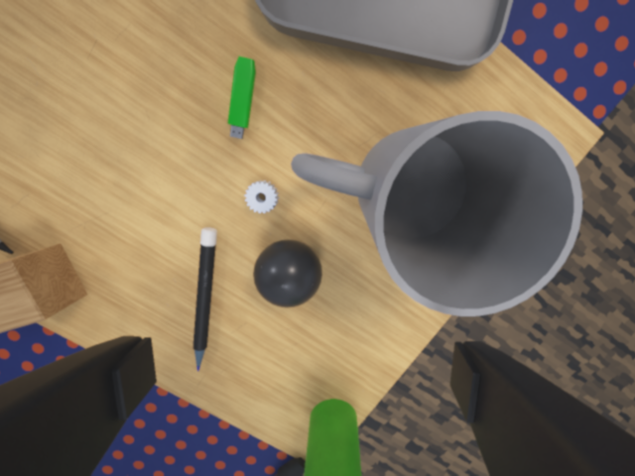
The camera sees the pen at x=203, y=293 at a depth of 0.241 meters.
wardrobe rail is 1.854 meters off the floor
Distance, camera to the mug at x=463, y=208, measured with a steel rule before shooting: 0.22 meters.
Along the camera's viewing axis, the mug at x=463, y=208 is 0.22 meters out.
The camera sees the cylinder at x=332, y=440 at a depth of 0.234 meters.
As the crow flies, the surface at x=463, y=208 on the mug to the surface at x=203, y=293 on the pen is 0.183 meters.
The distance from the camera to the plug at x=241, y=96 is 0.215 meters.
